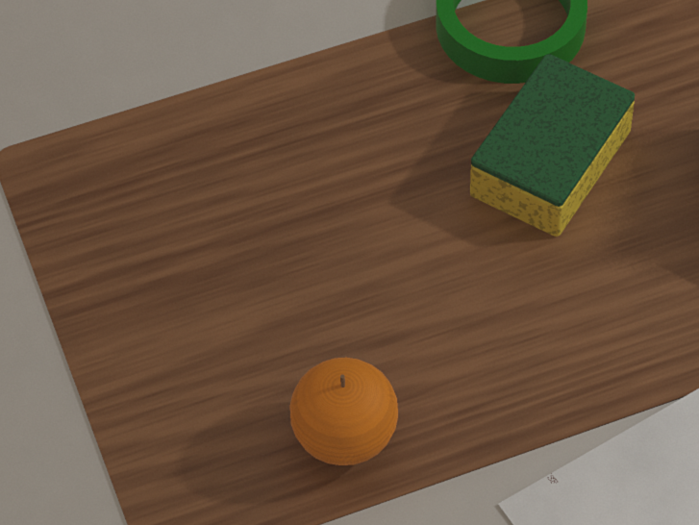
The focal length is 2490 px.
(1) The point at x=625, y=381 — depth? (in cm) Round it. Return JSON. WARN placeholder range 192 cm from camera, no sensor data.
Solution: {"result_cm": 146}
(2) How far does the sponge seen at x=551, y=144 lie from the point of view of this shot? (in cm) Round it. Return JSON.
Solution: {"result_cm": 151}
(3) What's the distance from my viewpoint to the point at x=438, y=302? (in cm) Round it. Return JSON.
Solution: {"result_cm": 150}
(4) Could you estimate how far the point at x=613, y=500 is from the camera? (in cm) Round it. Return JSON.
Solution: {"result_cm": 142}
